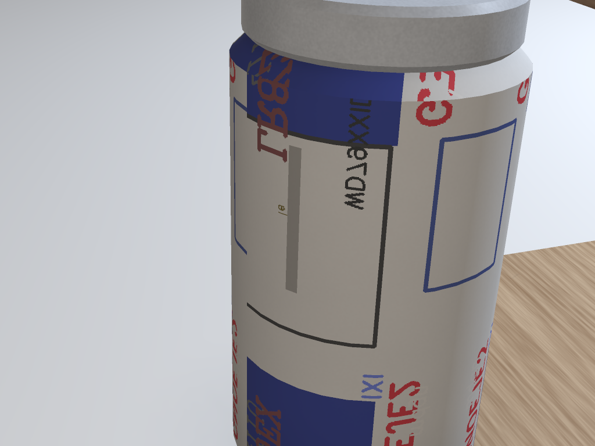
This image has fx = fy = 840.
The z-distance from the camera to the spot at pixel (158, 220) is 425 mm.
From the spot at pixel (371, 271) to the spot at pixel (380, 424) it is 49 mm.
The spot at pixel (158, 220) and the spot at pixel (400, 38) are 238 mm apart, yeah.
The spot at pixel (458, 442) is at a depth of 228 mm.
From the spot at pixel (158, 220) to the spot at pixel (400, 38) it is 238 mm.
